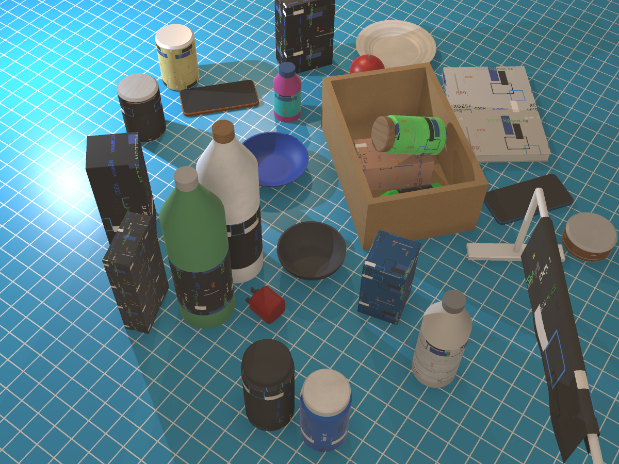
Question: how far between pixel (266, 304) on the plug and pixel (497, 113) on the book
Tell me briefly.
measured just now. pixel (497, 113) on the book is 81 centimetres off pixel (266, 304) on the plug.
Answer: It comes to 81 centimetres.

